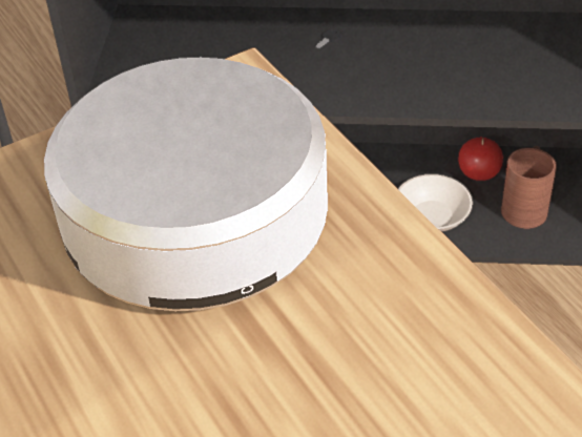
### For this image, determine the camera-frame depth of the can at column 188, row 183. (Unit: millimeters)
305

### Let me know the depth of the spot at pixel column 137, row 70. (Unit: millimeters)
342

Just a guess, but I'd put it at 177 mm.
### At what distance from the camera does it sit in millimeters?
342

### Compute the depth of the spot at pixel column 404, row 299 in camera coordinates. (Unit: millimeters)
317

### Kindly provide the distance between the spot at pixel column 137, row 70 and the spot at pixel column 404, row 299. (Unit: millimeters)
113

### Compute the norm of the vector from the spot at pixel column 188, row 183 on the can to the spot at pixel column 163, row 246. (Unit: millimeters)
22

